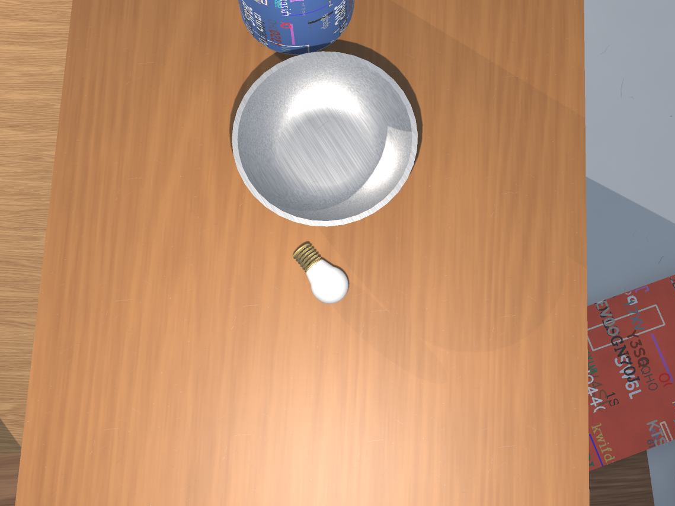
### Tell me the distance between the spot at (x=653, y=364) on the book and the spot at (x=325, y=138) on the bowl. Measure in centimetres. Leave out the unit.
49

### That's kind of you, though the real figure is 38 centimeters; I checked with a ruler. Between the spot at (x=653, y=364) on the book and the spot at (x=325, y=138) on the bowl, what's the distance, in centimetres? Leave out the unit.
38

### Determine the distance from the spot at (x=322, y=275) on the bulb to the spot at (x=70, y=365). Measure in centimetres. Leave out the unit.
11

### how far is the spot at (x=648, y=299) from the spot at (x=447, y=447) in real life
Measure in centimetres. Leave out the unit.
37

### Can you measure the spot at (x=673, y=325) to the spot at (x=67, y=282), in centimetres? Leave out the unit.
46

